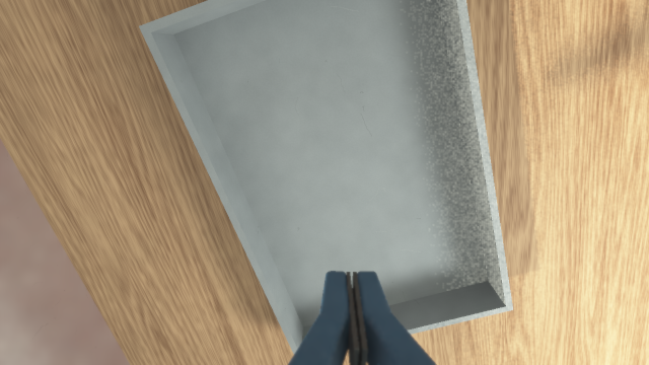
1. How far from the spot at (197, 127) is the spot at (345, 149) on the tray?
Approx. 3.9 inches
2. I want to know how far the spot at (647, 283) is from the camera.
Approx. 11.4 inches
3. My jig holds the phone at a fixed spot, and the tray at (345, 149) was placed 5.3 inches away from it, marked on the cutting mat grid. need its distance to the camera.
5.3 inches
